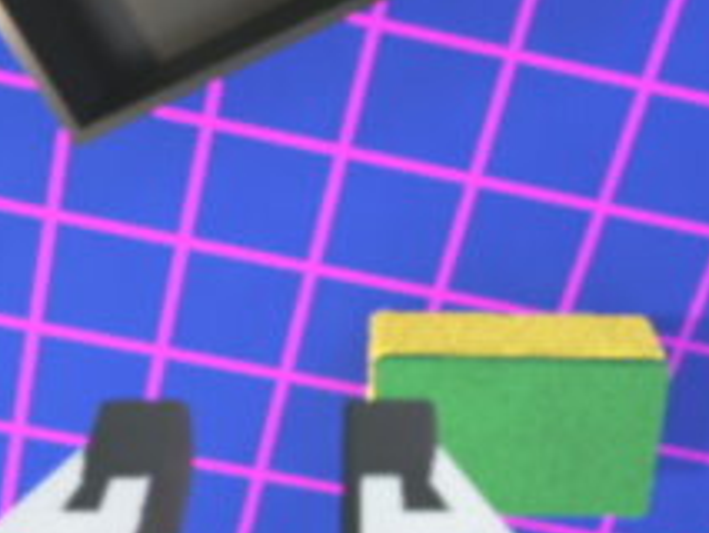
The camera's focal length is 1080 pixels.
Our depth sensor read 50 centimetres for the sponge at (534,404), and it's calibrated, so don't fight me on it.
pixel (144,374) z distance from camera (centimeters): 54
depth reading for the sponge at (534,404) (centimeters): 50
